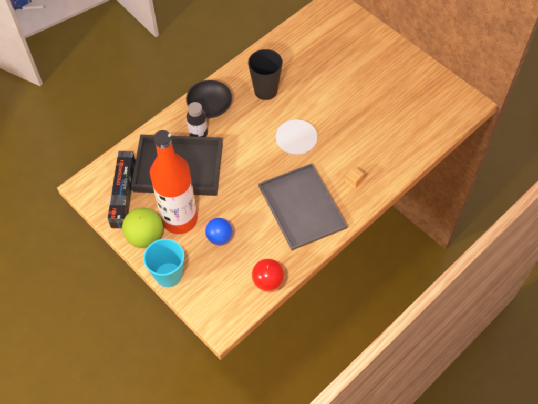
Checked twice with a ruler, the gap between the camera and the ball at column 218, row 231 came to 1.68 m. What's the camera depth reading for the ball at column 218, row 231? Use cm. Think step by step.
Distance from the camera ≈ 168.0 cm (your figure)
Answer: 168.0 cm
